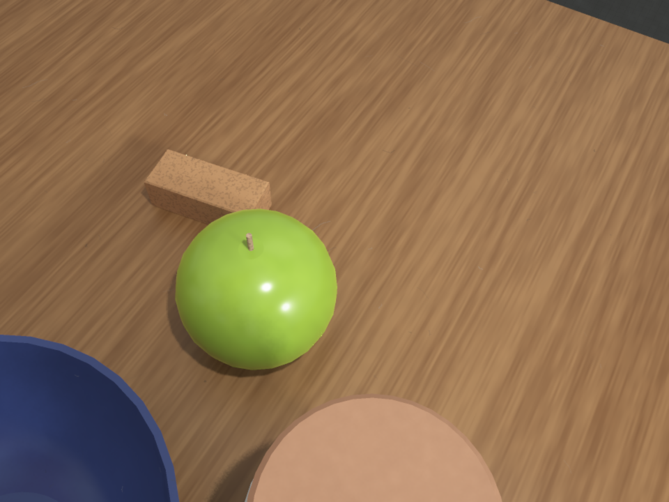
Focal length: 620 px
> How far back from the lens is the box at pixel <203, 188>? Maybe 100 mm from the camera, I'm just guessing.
Looks like 349 mm.
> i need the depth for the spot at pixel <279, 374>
315 mm.
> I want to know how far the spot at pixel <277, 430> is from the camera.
Approximately 299 mm.
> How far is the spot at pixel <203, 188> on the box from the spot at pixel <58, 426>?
roughly 143 mm
